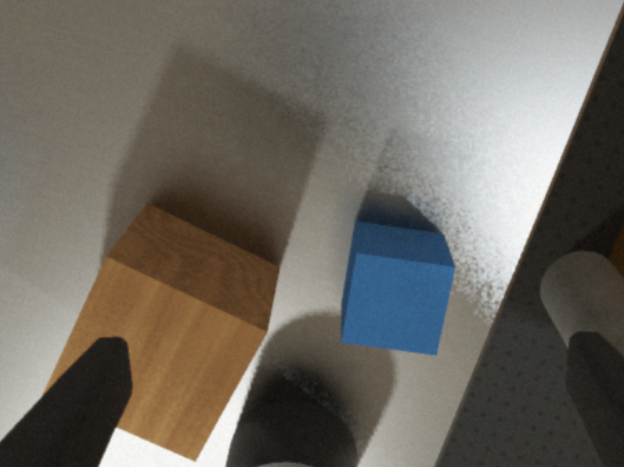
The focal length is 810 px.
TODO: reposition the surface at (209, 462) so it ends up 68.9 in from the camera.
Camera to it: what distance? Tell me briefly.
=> 11.6 in.
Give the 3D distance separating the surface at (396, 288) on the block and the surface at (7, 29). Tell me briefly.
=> Approximately 5.5 in.
